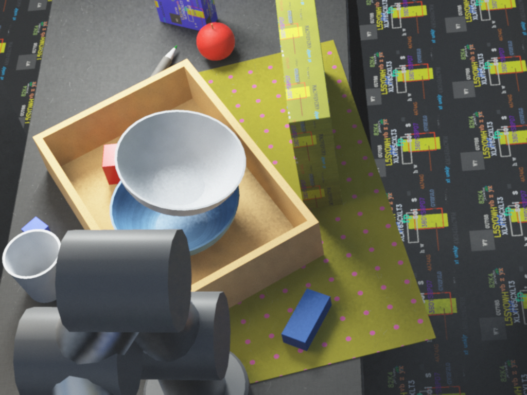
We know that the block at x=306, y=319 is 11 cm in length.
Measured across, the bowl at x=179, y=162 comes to 24 cm.
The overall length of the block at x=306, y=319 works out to 11 cm.
